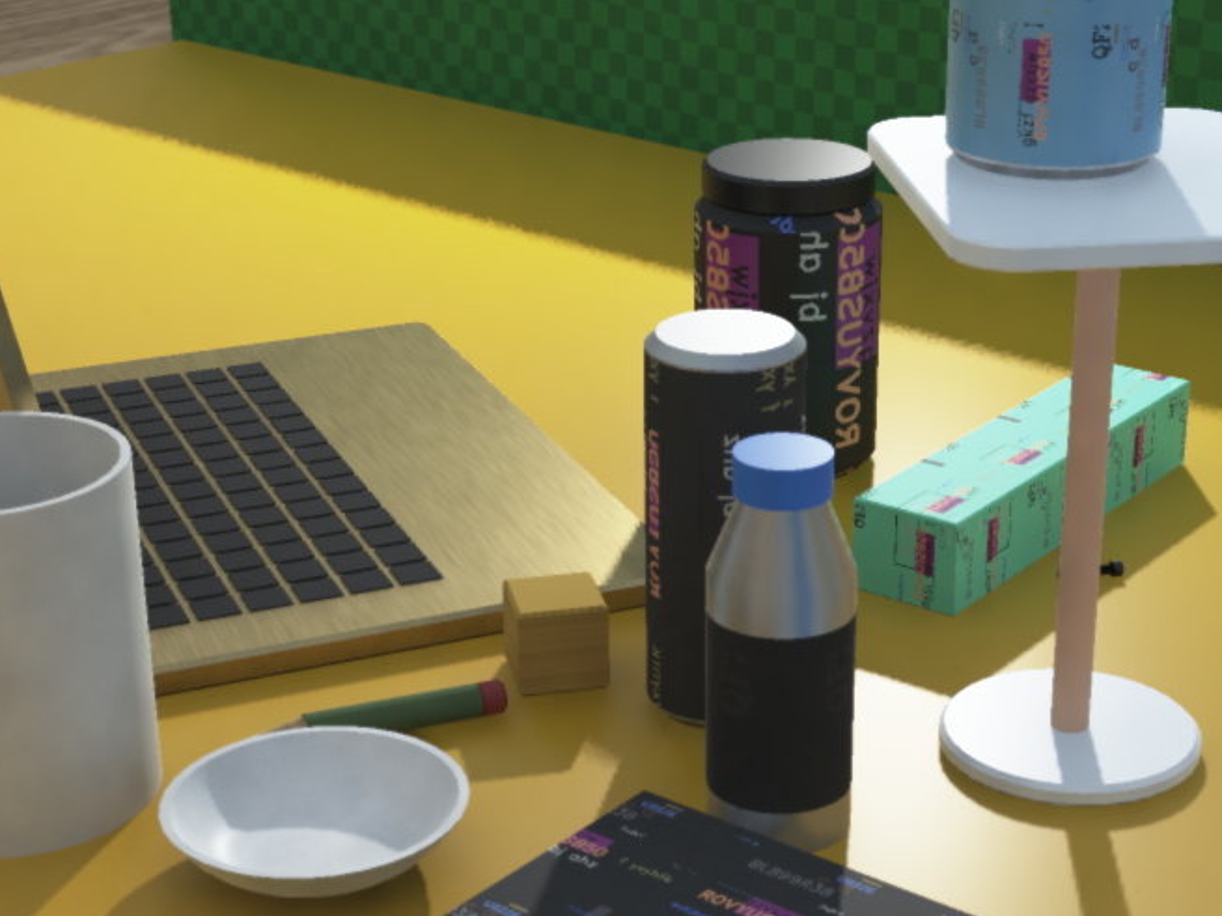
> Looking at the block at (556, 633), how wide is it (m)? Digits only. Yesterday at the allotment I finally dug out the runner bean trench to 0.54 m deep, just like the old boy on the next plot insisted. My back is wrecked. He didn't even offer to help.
0.036
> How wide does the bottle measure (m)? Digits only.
0.045
